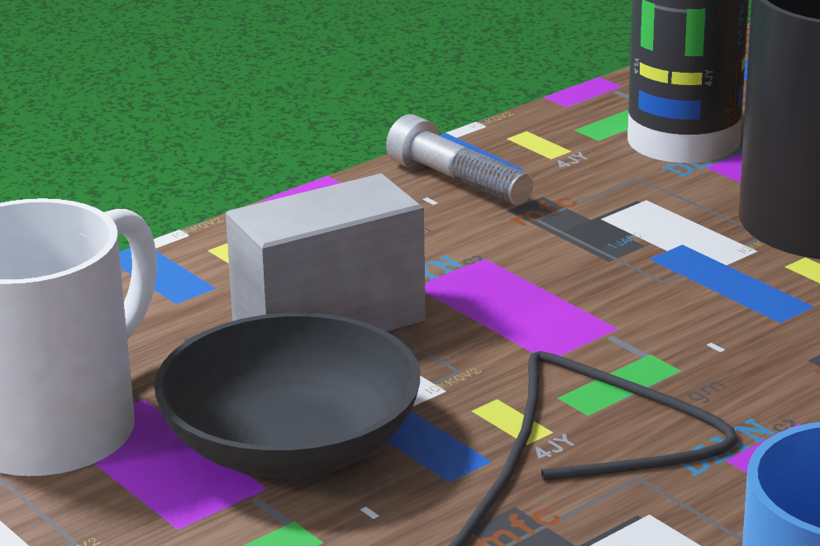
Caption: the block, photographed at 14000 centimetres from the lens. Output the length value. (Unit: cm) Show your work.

14000 centimetres can't be right, so I'll go by the picture.
Distance from the camera ≈ 86.9 cm
Edge pixels: (228, 256), (424, 251)
Apparent size = √((424 - 228)² + (256 - 251)²) = 196 px
Focal length ≈ 2110 px
Physical size = distance from the camera · apparent size / focal length = 86.9 · 196 / 2110 = 8.1 cm
